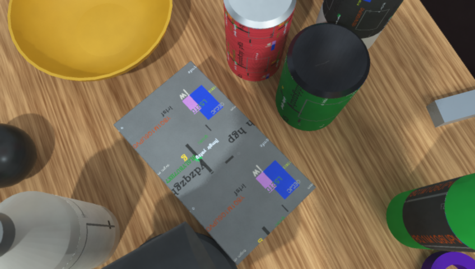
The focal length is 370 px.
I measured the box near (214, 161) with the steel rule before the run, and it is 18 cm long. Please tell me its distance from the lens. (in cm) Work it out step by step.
Actual size = 18.0 cm (given)
Opposite edges: (148, 95), (276, 226)
Size in pixels = sqrt((276 - 148)^2 + (226 - 95)^2) = 183 px
Depth = focal length * actual size / size in pixels = 370 * 18.0 / 183 = 36.4 cm
